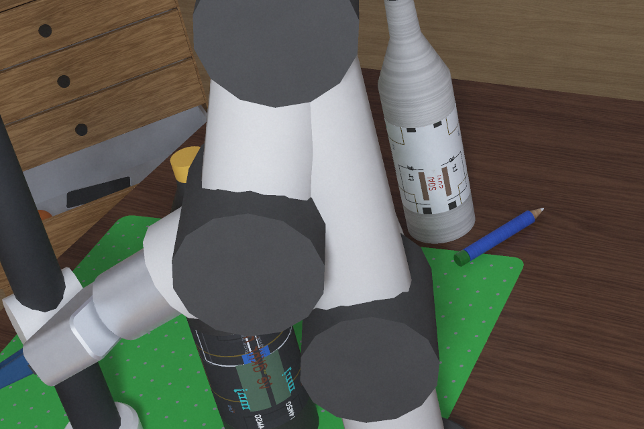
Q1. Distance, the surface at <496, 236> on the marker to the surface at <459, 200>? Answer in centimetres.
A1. 5.6 centimetres or so.

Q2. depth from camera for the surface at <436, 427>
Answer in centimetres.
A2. 105.9 centimetres.

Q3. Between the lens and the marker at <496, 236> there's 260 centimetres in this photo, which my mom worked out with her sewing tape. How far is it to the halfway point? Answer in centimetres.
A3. It works out to 130 centimetres.

